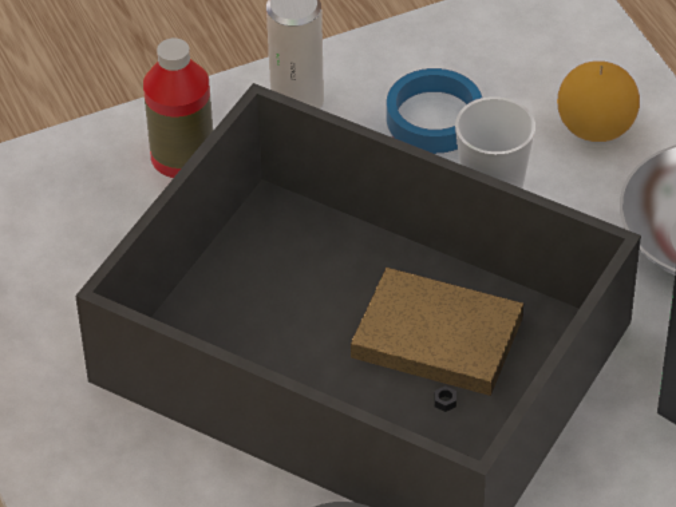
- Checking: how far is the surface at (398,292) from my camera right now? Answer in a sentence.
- It's 225 cm away.
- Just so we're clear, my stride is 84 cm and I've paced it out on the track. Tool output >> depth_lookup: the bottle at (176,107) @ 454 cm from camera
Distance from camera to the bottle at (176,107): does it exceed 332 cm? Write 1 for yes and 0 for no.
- 1
